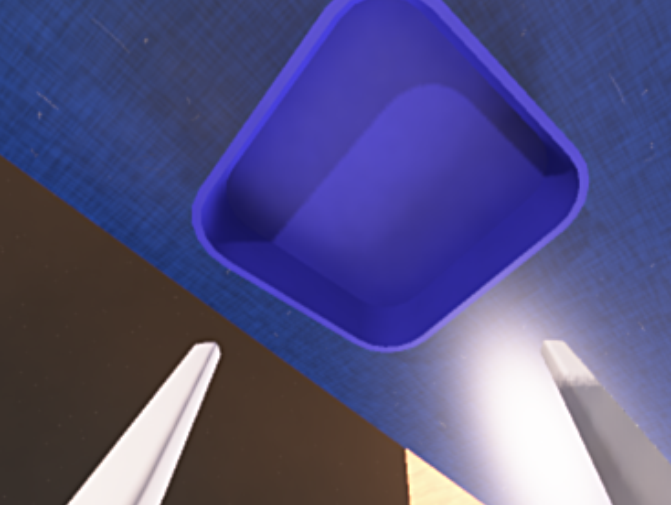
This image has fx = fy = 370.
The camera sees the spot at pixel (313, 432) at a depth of 0.81 m.
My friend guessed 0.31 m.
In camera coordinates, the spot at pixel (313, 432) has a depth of 0.81 m.
